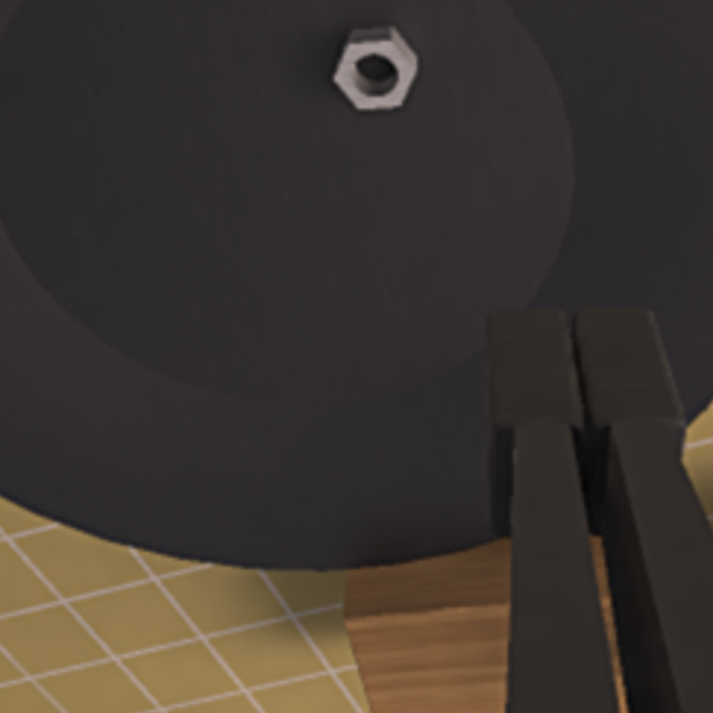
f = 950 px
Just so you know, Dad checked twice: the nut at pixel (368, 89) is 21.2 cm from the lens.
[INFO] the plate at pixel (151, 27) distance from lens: 21.1 cm
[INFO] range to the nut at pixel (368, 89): 21.2 cm
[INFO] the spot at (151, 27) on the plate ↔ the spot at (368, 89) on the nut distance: 5.1 cm
